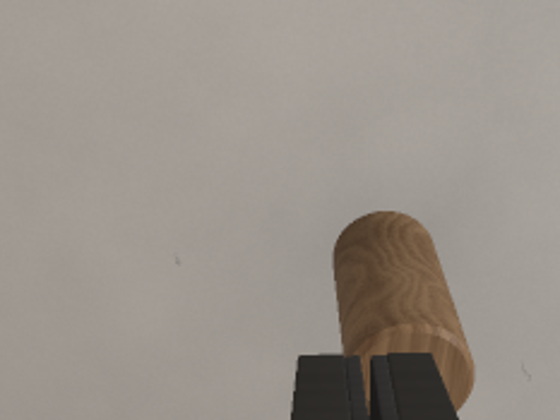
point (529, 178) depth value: 19 centimeters
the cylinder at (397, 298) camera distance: 16 centimeters
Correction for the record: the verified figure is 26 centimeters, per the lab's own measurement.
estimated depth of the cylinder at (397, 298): 26 centimeters
